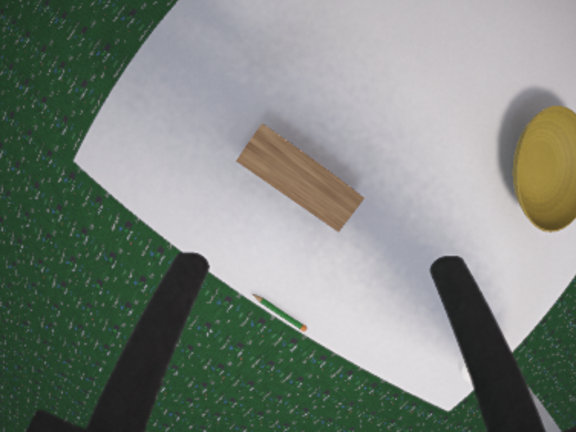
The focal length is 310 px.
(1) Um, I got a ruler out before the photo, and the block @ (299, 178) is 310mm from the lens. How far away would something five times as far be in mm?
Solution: 1550
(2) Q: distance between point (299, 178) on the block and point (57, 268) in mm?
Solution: 1528
